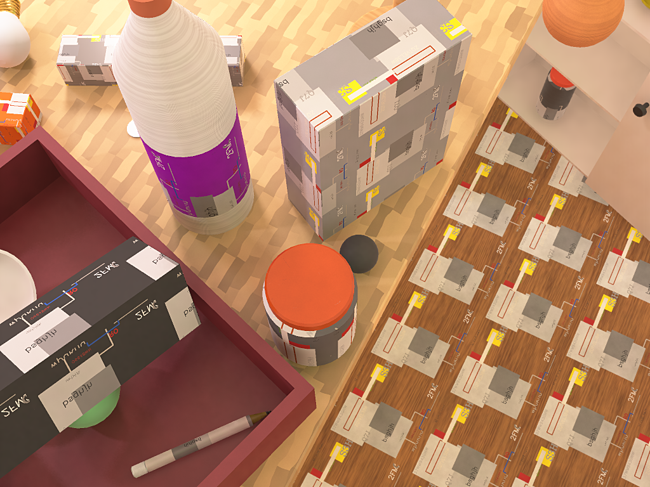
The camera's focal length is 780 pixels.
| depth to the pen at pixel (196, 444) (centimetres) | 70 |
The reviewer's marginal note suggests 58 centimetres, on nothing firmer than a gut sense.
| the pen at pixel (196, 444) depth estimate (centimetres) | 70 |
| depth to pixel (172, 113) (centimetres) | 60 |
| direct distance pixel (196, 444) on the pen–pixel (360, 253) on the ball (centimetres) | 23 |
